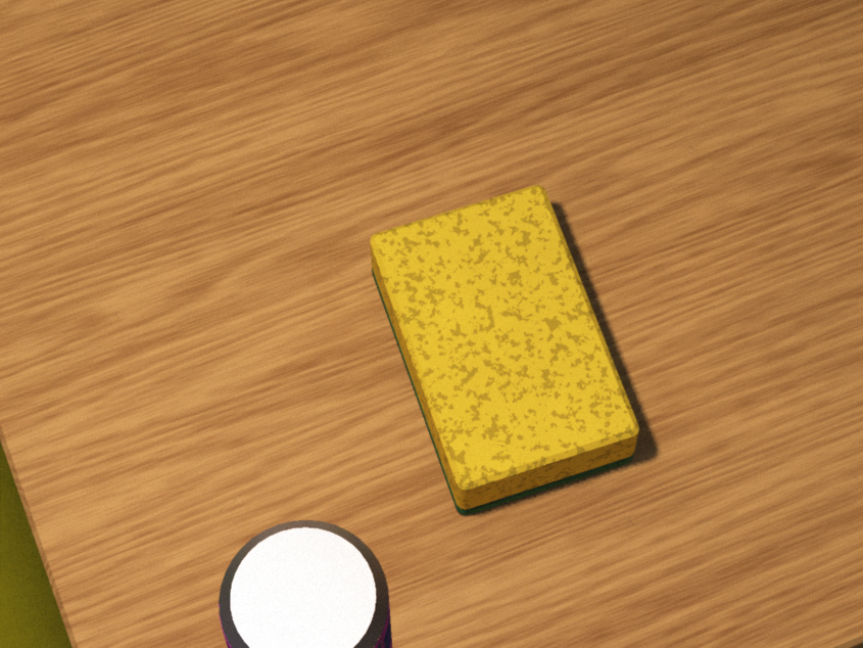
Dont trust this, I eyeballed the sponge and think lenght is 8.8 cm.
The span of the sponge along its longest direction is 11.2 cm.
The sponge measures 7.3 cm across.
